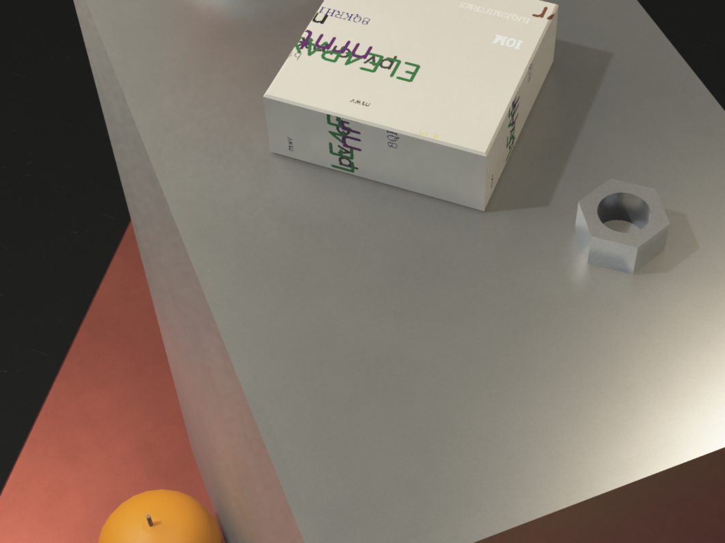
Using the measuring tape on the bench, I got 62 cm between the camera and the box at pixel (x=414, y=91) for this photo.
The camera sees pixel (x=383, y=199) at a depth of 63.1 cm.
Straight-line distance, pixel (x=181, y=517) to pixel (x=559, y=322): 58.9 cm.
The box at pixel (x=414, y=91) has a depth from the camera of 62 cm.
